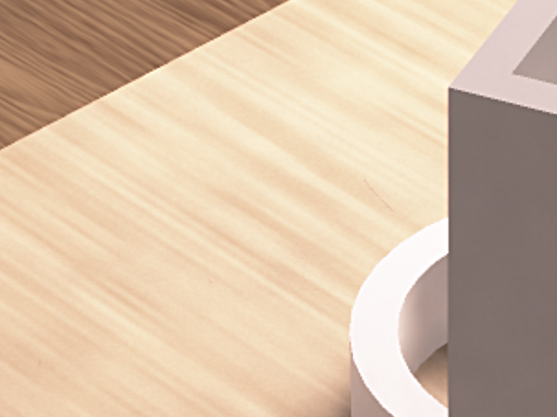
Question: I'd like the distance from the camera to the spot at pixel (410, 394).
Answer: Approx. 67 cm.

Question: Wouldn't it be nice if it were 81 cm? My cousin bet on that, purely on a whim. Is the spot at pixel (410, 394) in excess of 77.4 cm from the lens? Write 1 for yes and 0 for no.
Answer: 0

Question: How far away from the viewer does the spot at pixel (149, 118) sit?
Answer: Approx. 79.5 cm.

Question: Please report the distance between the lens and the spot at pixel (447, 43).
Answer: Approx. 81.8 cm.

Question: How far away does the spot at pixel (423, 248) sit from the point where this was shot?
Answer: Approx. 71 cm.

